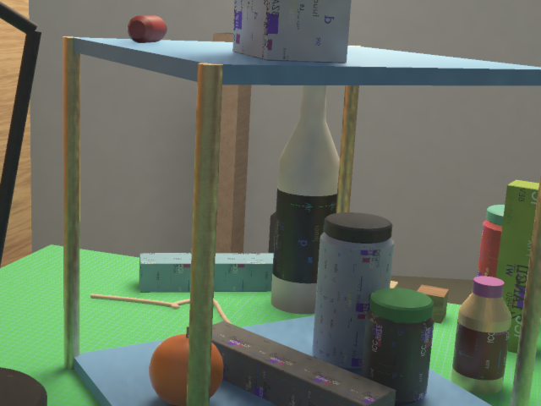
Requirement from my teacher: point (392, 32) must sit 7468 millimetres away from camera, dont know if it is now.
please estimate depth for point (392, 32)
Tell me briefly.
Somewhere near 4010 millimetres.
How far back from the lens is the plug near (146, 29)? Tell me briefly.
Estimated at 722 millimetres.
